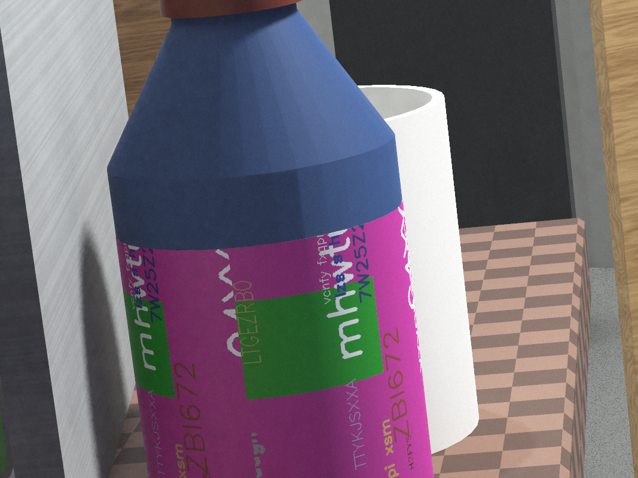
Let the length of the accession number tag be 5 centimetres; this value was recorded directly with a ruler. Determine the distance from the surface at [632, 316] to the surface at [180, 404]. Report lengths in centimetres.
114

